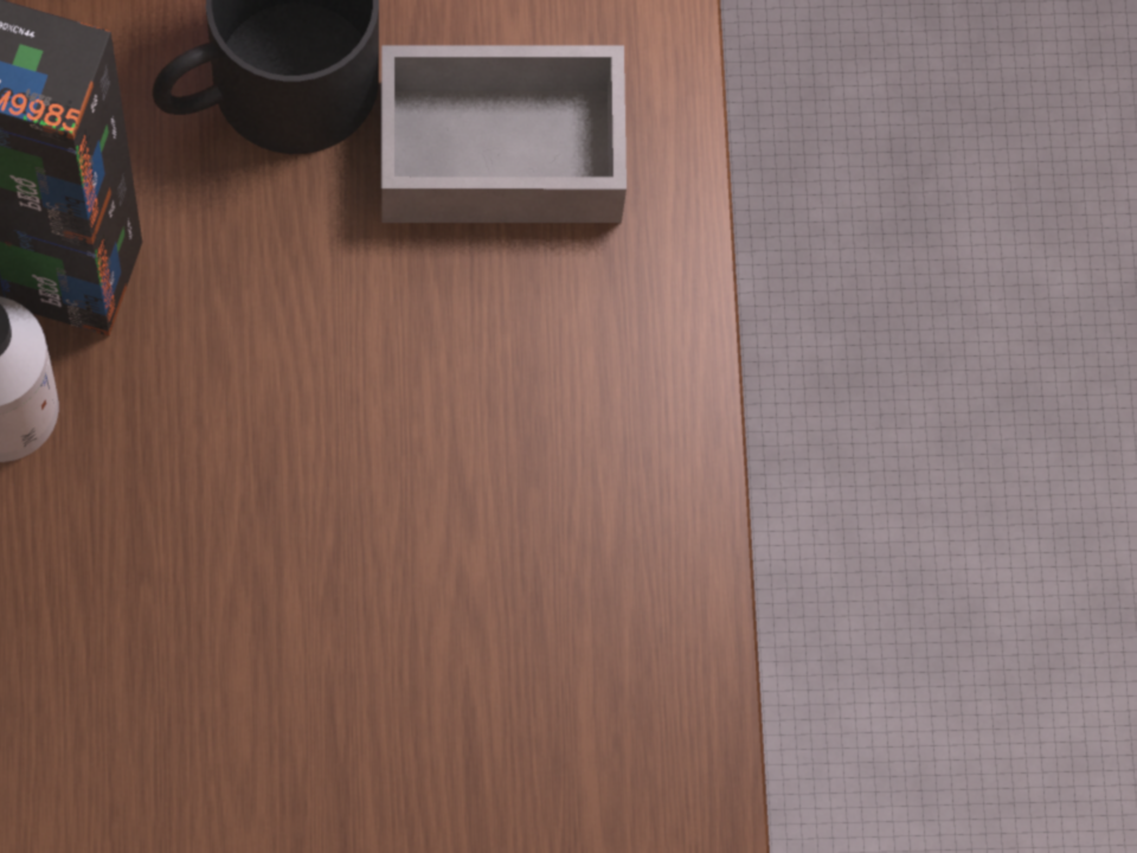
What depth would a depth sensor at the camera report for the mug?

7.6 ft

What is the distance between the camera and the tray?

7.5 ft

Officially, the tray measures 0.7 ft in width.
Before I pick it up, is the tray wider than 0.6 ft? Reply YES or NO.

YES

